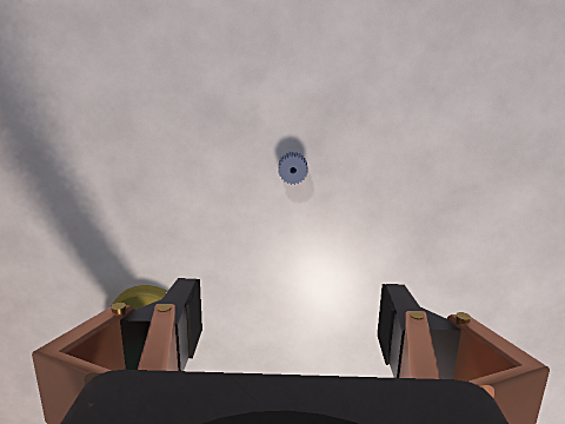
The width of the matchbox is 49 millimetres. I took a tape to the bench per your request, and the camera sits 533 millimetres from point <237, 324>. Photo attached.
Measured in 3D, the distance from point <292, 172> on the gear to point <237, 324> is 200 millimetres.
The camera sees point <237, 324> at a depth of 533 millimetres.
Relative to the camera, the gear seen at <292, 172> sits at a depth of 454 millimetres.
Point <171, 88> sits 445 millimetres from the camera.
